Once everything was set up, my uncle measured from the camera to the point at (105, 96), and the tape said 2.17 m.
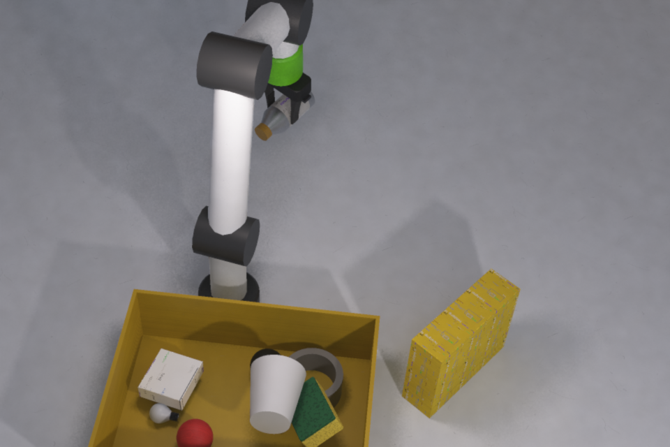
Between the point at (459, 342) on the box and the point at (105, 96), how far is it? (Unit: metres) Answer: About 0.98 m.
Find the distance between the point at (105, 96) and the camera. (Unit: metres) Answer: 2.17 m.
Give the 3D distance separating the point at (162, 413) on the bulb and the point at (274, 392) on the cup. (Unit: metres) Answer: About 0.21 m.
